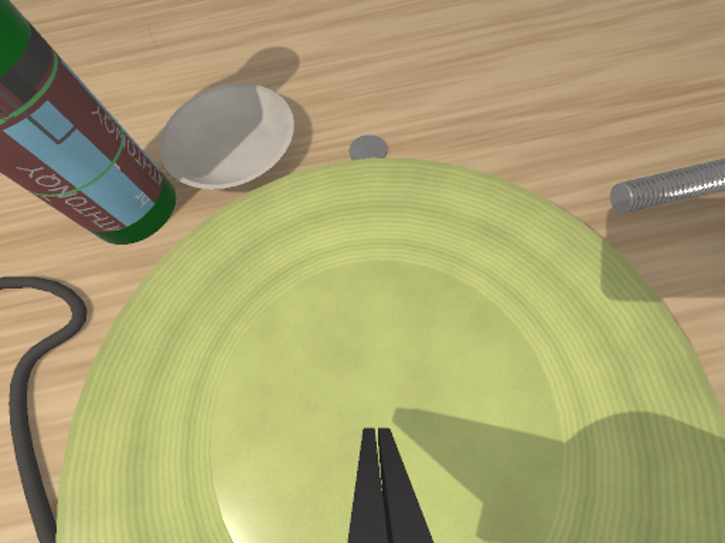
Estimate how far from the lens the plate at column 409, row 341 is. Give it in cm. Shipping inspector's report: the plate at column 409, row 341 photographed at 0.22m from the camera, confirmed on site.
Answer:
22 cm
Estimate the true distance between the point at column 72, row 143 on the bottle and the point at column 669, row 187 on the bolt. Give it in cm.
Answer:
34.1 cm
